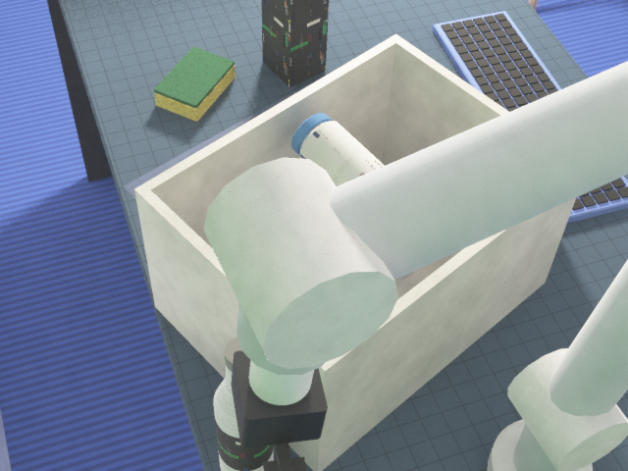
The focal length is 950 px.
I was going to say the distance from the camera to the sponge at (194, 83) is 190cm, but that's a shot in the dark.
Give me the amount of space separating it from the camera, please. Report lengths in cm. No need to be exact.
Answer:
140cm.
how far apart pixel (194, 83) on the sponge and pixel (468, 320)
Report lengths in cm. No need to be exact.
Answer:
57cm.
